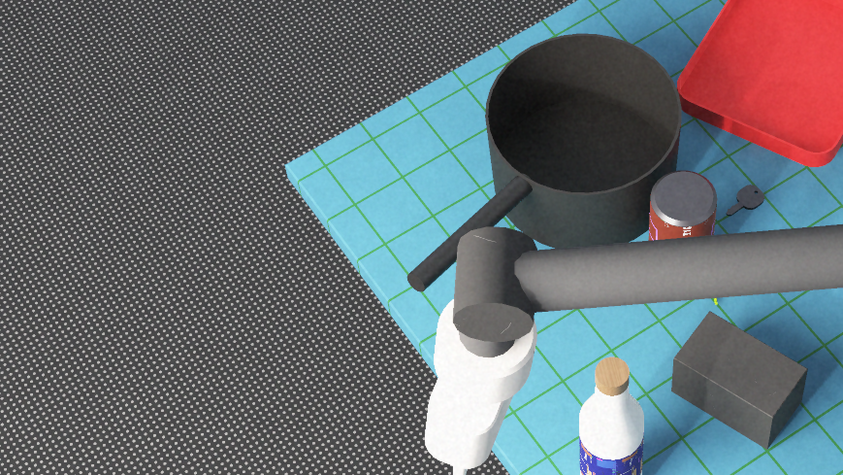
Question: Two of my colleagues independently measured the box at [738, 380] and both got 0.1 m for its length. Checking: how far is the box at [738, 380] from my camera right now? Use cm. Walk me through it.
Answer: Actual size: about 10.0 cm, as given
Edge pixels: (683, 346), (792, 412)
Apparent size = sqrt((792 - 683)^2 + (412 - 346)^2) = 127 px
Focal length: about 2030 px
Depth = focal length * actual size / apparent size = 2030 * 10.0 / 127 = 159.8 cm
